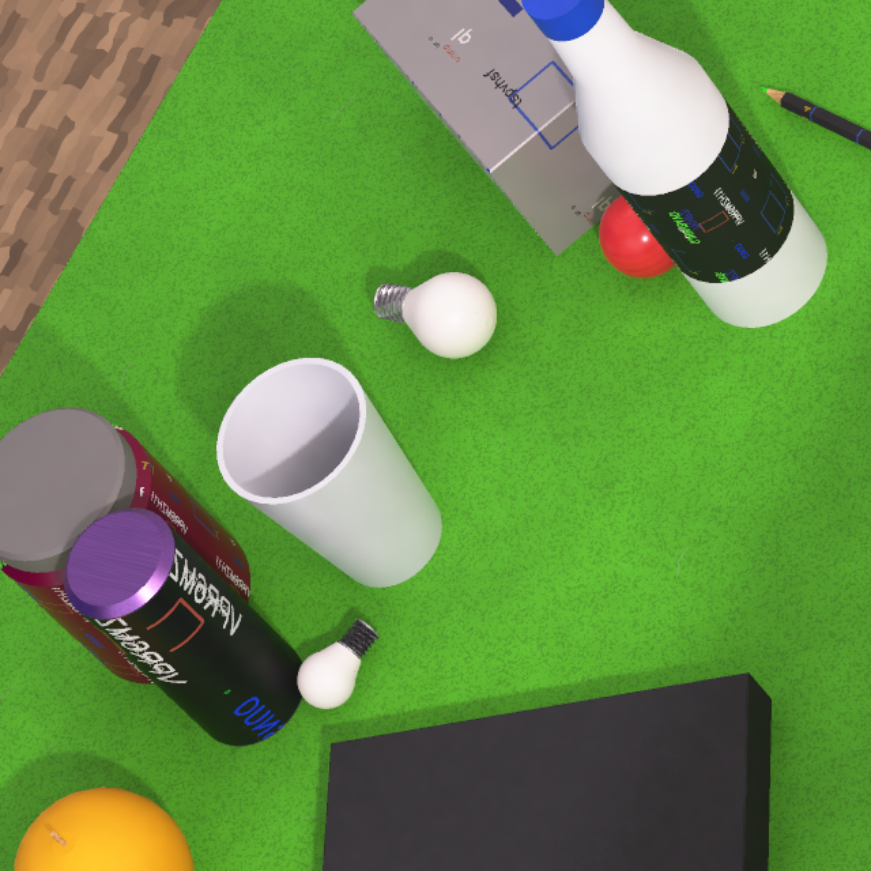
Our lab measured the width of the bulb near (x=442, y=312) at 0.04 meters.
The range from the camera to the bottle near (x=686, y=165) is 2.65 meters.
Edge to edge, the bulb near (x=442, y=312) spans 0.04 meters.
